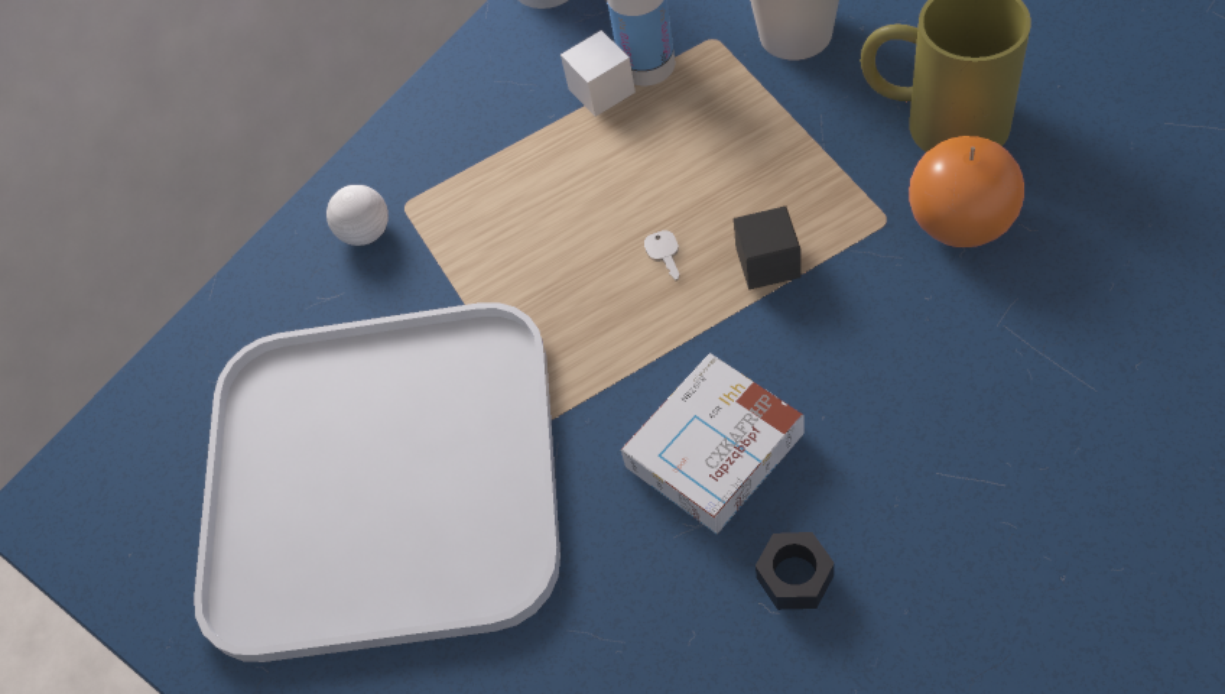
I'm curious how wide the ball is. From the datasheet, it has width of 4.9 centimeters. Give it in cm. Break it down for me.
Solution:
True span ≈ 4.9 cm (given)
There's nothing to calculate: the width is 4.9 cm.
